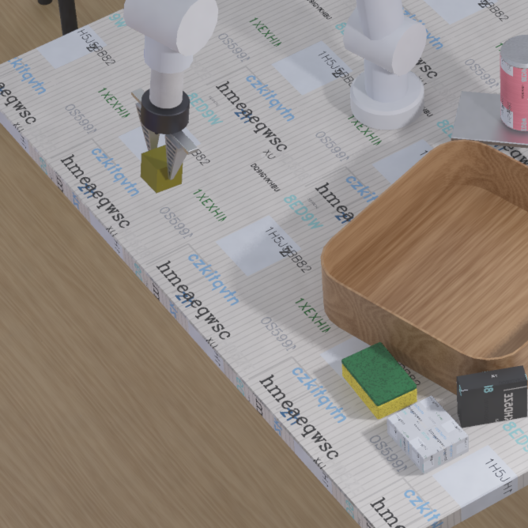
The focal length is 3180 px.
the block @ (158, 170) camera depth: 4 m
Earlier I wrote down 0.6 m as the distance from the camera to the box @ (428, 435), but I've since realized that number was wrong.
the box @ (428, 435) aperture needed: 0.1 m
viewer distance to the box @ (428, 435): 3.9 m
